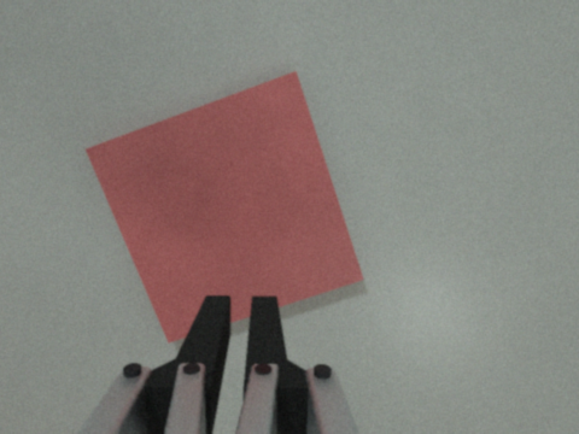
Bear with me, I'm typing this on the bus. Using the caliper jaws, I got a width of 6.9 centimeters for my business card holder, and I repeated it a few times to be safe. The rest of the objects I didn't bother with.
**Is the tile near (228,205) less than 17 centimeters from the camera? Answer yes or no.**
No.

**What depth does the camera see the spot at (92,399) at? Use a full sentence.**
The z-distance from the camera to the spot at (92,399) is 23.7 centimeters.

